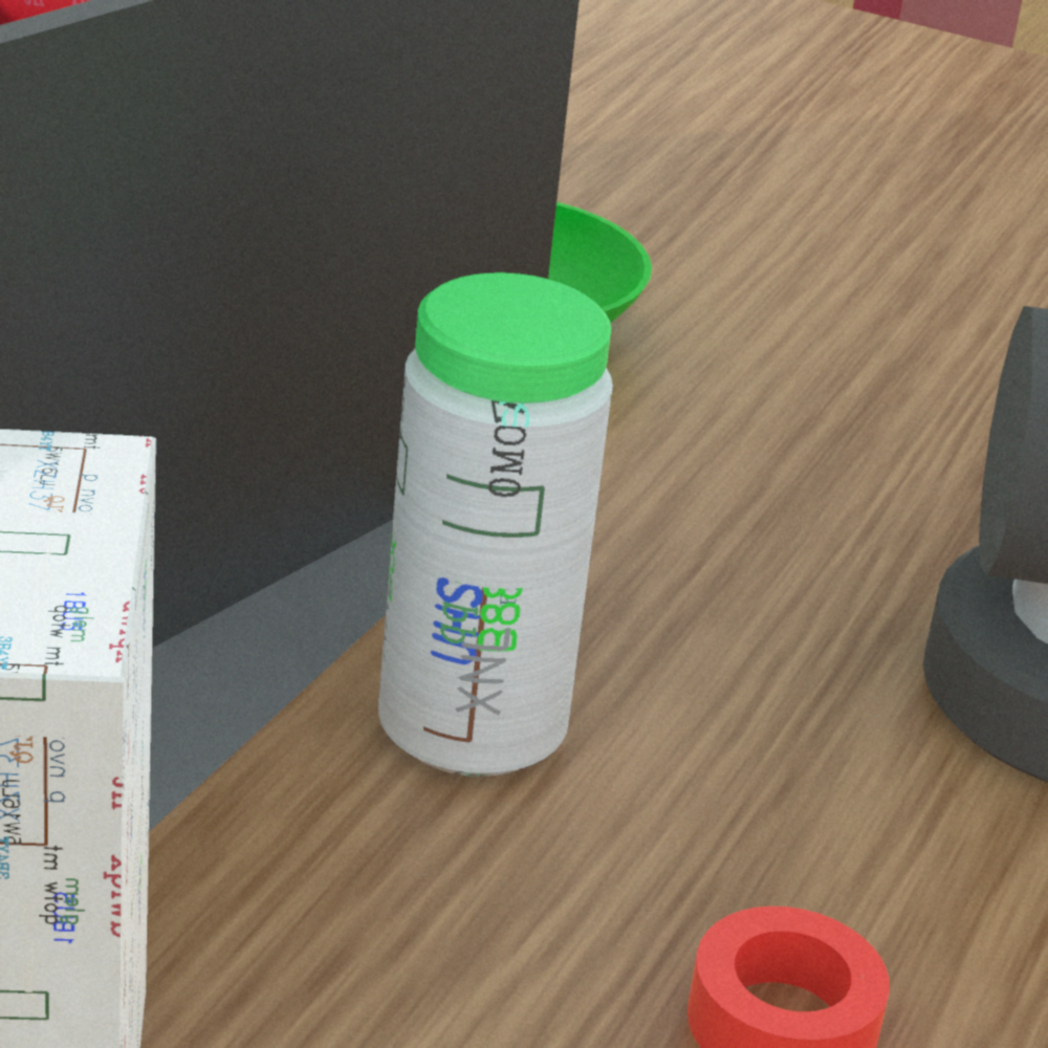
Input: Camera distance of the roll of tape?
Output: ~26.6in
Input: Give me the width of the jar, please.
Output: ~2.3in
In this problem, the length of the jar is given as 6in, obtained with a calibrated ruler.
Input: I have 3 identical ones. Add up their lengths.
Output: 18in
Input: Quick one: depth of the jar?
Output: ~27.1in
